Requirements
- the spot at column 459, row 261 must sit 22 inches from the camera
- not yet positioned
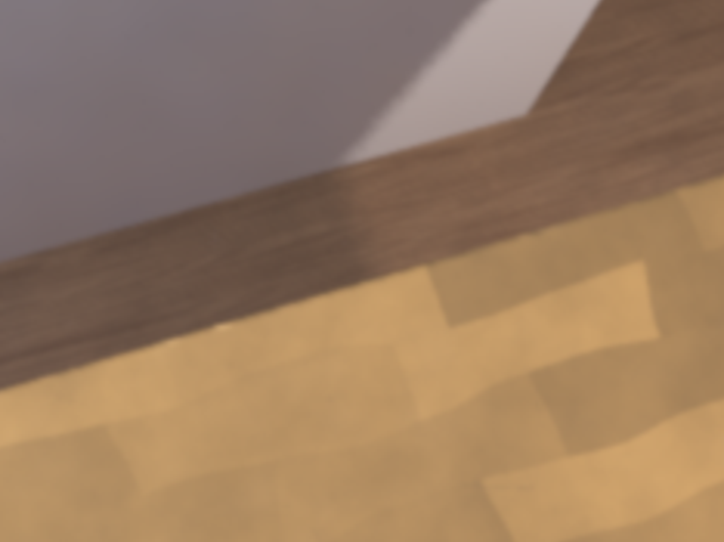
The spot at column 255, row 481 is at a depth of 16.8 inches.
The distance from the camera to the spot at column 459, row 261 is 18 inches.
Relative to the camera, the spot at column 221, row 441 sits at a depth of 16.9 inches.
